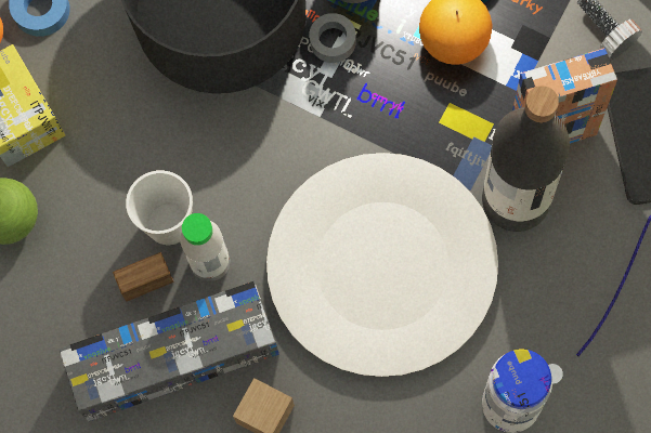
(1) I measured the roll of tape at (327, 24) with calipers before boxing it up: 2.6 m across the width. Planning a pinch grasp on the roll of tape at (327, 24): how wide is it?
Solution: Roughly 0.05 m. The 2.6 m figure must have the wrong number or unit.
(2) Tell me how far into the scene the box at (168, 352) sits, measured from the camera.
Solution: 1.66 m
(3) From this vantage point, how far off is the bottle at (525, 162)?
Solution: 1.58 m
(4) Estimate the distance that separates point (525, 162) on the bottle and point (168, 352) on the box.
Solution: 0.42 m
